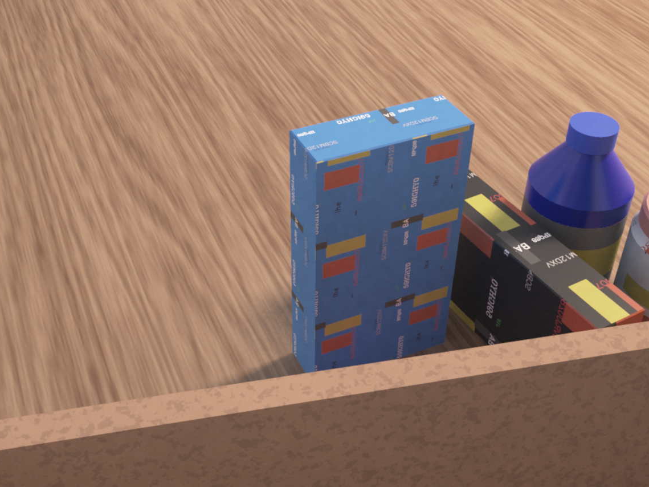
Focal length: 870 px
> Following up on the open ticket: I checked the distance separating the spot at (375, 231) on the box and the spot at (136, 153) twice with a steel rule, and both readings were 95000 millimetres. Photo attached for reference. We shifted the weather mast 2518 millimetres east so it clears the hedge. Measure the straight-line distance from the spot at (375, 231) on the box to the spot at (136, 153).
It looks closer to 335 millimetres, so I'd double-check that 95000 millimetres.
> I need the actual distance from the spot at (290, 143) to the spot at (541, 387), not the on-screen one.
197 millimetres
